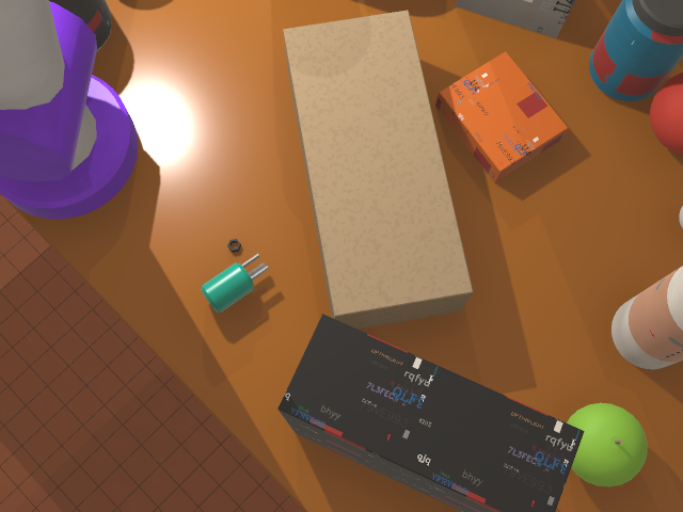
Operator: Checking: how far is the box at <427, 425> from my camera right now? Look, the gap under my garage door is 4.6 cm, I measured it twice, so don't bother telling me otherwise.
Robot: 43.5 cm
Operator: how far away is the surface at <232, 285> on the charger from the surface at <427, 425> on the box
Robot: 24.6 cm
